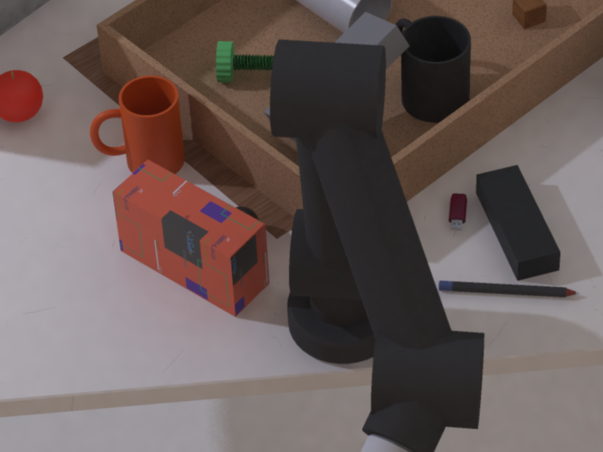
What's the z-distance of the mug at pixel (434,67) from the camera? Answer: 2.62m
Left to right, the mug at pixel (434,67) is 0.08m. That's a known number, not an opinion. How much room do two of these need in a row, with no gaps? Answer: 0.16m
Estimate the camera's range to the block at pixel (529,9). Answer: 2.84m
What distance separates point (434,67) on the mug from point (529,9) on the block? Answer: 0.21m
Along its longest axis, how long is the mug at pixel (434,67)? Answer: 0.12m
